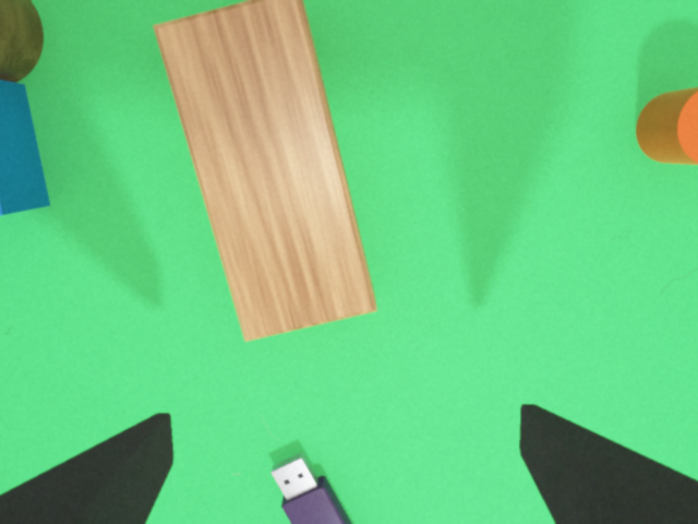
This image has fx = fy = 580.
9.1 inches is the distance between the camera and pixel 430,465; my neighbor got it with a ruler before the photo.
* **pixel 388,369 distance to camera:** 8.8 inches
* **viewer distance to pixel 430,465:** 9.1 inches
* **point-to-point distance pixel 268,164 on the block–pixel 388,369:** 3.6 inches
